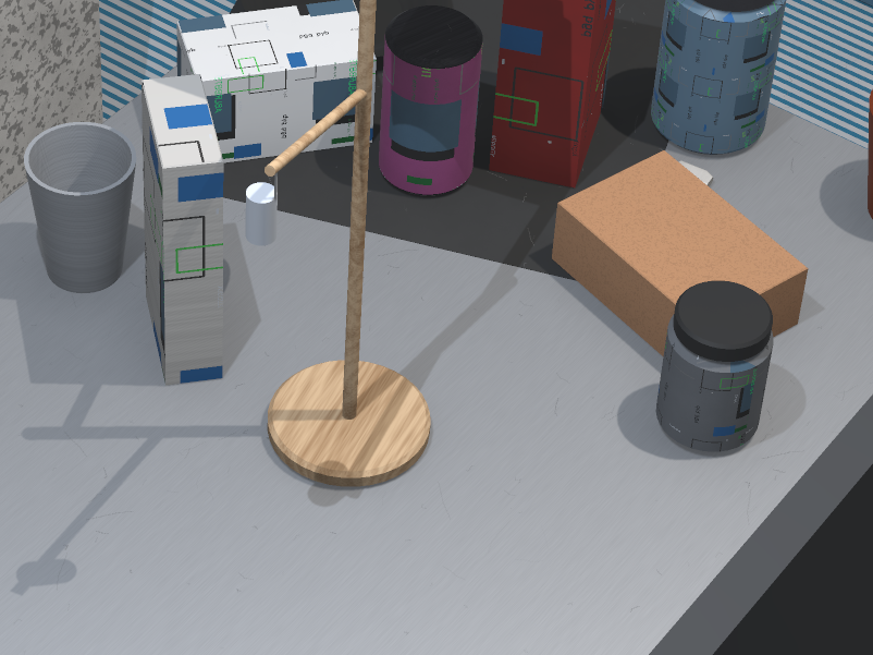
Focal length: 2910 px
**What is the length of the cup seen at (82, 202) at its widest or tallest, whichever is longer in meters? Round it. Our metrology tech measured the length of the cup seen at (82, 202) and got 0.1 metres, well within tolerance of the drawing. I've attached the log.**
0.1 metres.

